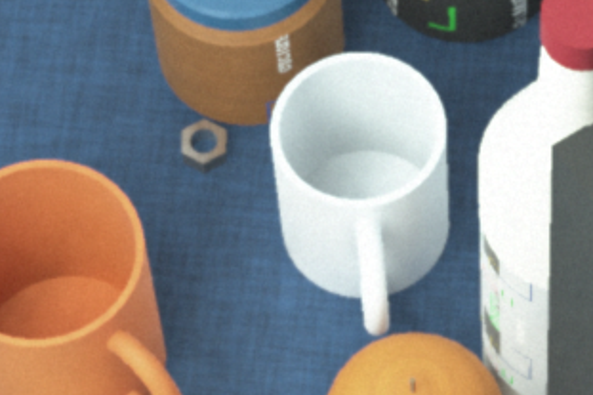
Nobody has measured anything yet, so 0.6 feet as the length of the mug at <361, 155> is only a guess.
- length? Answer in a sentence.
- I'd say 0.4 feet.
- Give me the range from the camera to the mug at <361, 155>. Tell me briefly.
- 5.3 feet or so.
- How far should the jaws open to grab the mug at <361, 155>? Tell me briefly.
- 0.2 feet, roughly.
